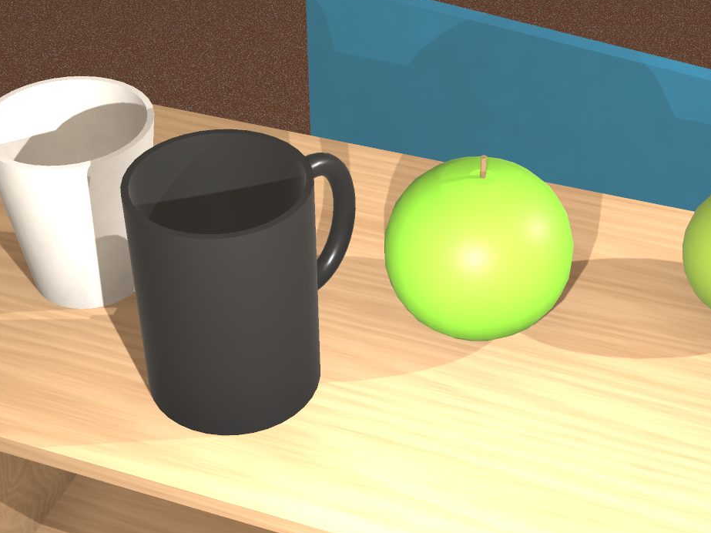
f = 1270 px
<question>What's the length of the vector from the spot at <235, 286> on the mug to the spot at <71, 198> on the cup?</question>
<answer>105 mm</answer>
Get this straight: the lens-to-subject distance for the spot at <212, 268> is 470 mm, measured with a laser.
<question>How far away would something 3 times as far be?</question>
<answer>1410 mm</answer>
